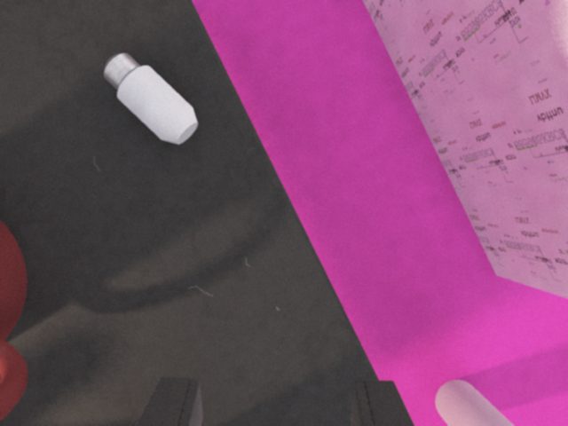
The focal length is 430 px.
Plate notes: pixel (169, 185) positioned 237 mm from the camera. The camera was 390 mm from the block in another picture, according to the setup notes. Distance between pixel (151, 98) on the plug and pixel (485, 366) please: 992 mm
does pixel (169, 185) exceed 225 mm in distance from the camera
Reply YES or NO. YES
